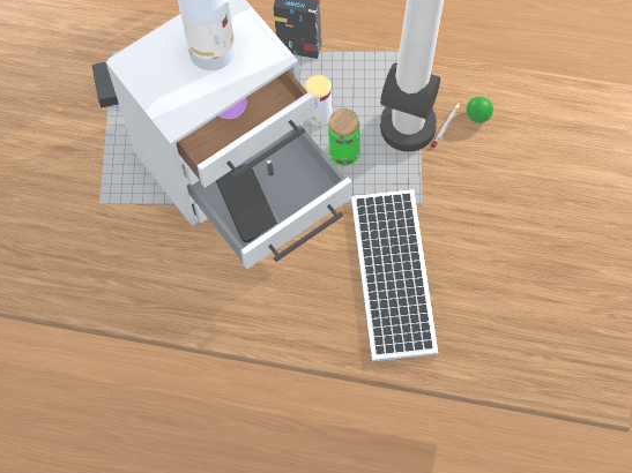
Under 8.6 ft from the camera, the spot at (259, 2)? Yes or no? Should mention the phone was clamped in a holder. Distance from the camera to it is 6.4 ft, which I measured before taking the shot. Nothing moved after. Yes.
